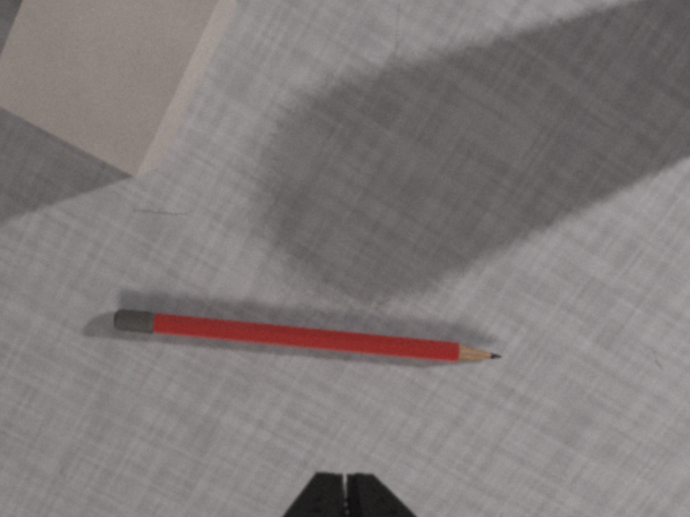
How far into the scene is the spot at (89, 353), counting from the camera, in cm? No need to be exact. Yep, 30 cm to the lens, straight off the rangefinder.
30 cm.

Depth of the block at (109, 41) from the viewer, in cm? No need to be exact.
Roughly 23 cm.

